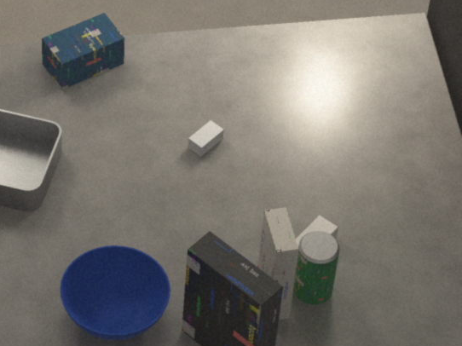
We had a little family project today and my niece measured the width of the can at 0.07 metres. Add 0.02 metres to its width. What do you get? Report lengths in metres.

It works out to 0.09 metres.

